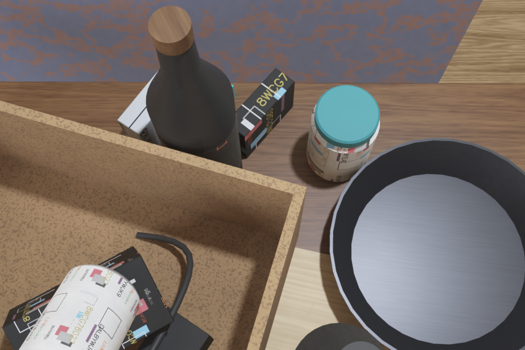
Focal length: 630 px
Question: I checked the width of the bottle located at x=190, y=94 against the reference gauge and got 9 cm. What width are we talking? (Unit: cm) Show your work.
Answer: Physical size = 9.0 cm (your figure)
There's nothing to calculate: the width is 9.0 cm.
